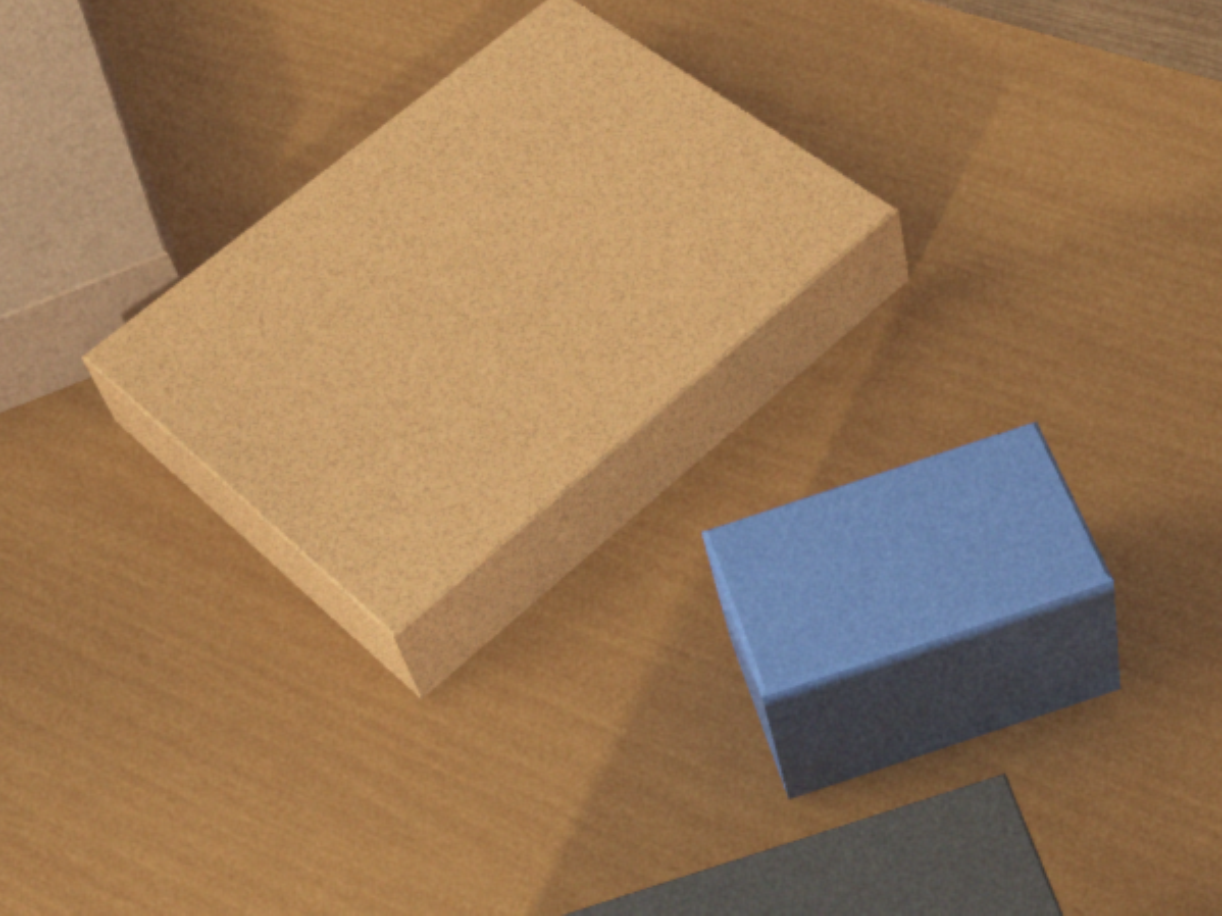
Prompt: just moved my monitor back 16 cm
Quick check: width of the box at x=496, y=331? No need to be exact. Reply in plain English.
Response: The box at x=496, y=331 measures 17 cm across.

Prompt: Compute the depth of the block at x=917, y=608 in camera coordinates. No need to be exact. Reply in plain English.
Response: The z-distance from the camera to the block at x=917, y=608 is 59 cm.

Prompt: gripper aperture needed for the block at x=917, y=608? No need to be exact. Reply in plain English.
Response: The block at x=917, y=608 has a width of 8 cm.

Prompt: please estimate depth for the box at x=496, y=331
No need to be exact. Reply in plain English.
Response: The distance between the lens and the box at x=496, y=331 is 69 cm.

